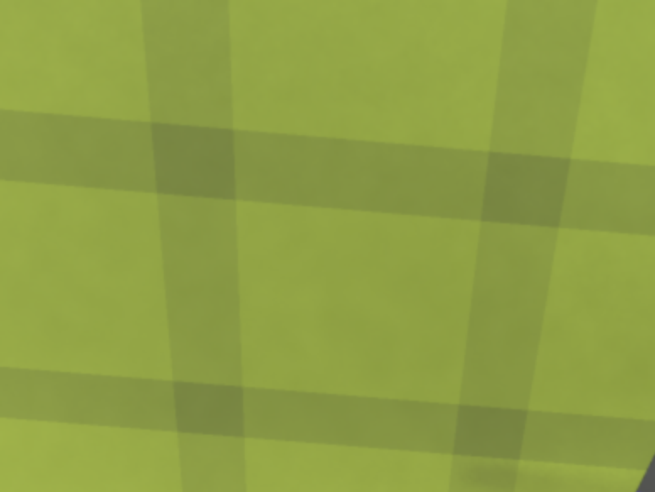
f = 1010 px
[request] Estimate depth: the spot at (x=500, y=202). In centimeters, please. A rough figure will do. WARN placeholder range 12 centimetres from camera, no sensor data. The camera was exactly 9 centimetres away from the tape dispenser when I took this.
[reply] 11 centimetres
